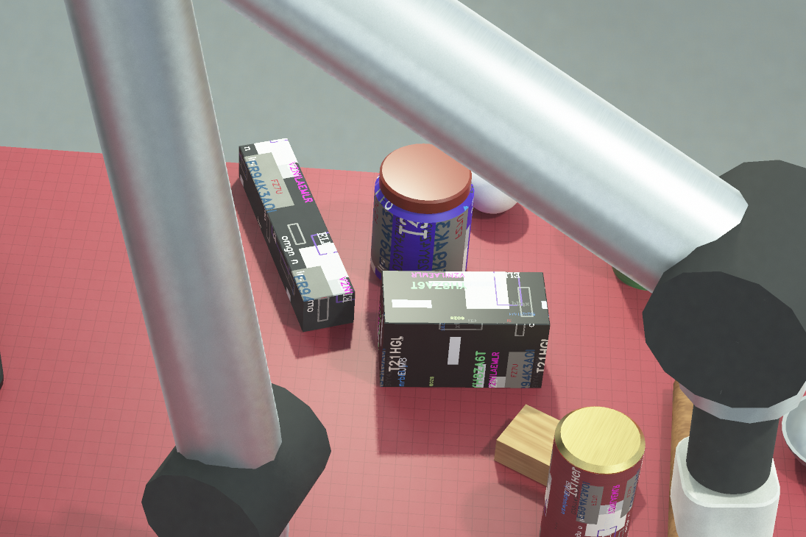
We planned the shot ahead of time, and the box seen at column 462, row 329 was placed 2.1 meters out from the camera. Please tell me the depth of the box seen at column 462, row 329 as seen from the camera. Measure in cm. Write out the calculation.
Distance from the camera = 210.0 cm (given)
There's nothing to calculate: the depth is 210.0 cm.
